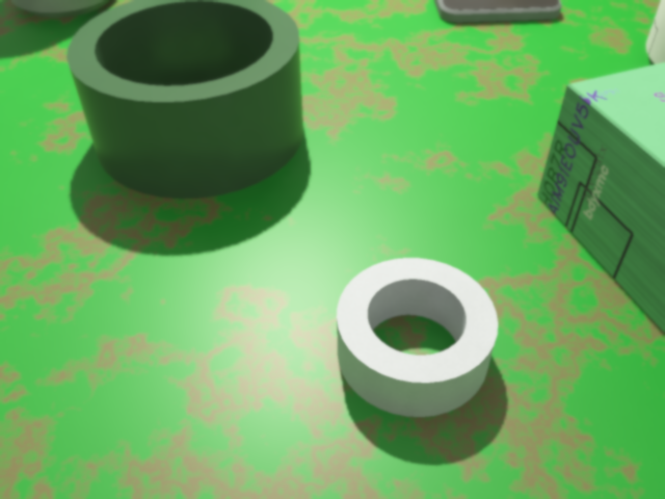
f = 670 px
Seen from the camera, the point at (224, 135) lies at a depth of 269 mm.
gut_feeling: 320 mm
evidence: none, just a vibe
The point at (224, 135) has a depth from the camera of 269 mm.
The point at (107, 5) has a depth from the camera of 421 mm.
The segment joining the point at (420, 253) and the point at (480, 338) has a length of 61 mm.
